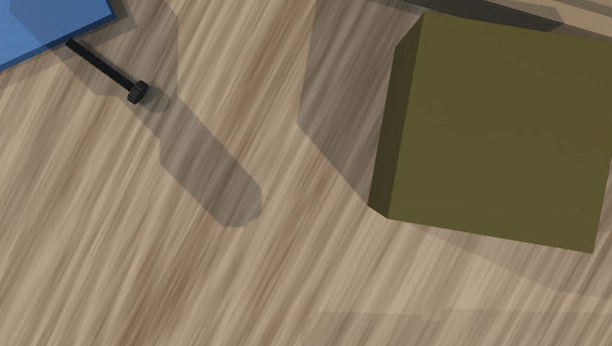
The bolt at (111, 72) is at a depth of 19.9 centimetres.
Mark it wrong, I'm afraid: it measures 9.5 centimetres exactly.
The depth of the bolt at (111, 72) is 9.5 centimetres.
